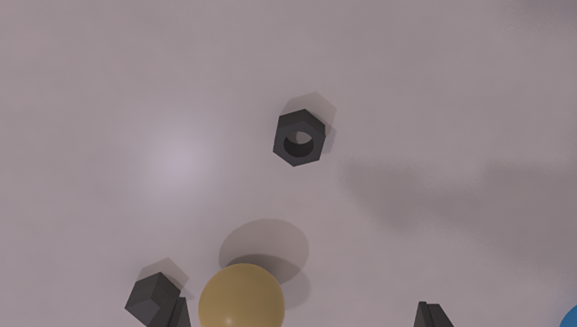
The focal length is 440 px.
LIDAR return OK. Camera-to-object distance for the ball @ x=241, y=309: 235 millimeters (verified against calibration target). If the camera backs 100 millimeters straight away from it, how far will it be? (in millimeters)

335

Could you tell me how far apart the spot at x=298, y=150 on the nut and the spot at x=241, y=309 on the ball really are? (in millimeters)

91

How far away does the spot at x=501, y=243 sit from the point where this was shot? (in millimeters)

254

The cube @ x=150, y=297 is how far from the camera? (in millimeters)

267

